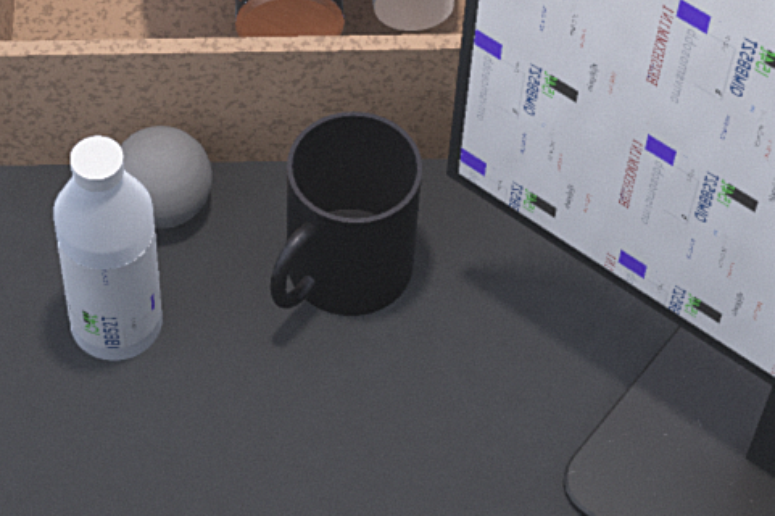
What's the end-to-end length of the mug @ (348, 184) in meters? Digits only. 0.13
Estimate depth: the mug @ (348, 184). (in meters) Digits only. 1.4
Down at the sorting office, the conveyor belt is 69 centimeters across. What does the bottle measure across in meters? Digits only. 0.06
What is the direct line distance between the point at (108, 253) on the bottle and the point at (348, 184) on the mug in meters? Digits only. 0.2
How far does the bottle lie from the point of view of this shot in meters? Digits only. 1.26
